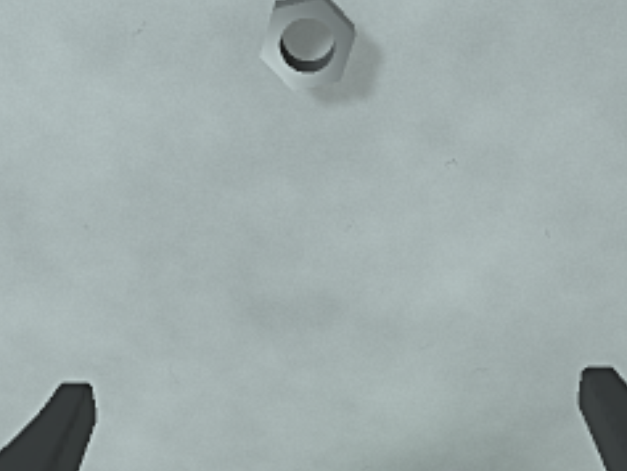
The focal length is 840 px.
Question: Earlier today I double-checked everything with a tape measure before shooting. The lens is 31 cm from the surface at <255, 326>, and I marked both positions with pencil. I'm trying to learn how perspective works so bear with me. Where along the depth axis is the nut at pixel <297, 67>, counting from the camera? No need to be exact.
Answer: 26 cm

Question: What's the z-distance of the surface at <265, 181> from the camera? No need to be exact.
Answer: 28 cm

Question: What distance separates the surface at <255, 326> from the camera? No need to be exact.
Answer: 31 cm

